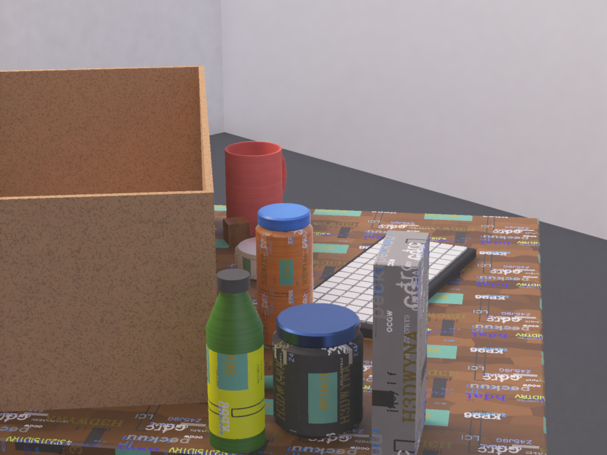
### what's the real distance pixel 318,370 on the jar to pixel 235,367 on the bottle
79mm

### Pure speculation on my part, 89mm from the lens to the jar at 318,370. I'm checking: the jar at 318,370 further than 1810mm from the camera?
no

